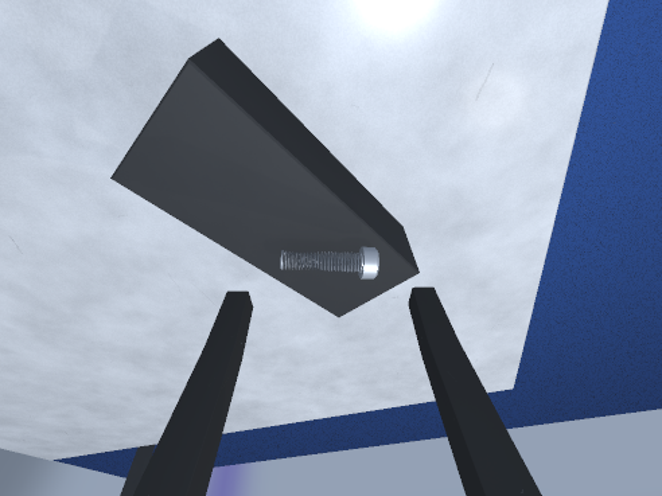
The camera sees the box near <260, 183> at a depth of 4.8 inches.
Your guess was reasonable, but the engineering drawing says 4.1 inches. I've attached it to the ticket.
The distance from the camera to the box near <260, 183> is 4.1 inches.
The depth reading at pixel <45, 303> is 7.8 inches.
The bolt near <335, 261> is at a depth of 4.7 inches.
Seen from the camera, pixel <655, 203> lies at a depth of 44.8 inches.
